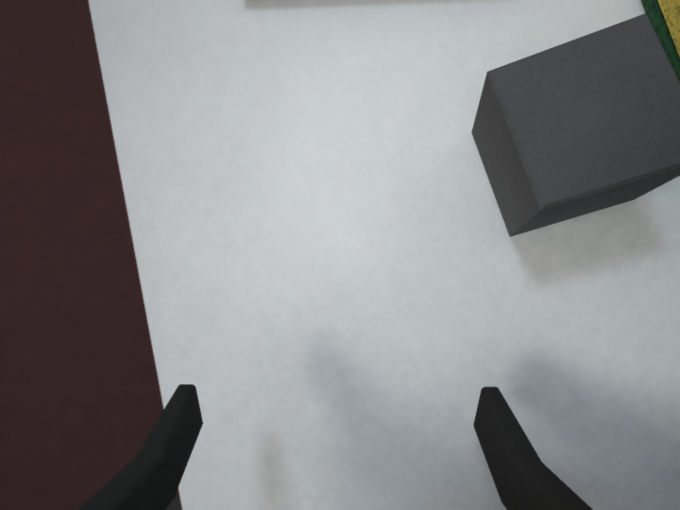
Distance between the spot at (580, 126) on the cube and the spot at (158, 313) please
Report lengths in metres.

The distance is about 0.159 m.

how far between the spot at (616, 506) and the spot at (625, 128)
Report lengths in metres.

Looks like 0.112 m.

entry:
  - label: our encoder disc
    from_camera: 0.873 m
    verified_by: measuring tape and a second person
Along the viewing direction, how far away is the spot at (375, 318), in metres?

Looks like 0.146 m.

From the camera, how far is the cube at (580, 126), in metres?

It's roughly 0.102 m from the lens.

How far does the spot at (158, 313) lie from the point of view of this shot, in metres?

Its depth is about 0.165 m.

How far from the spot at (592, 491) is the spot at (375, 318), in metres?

It's about 0.085 m.

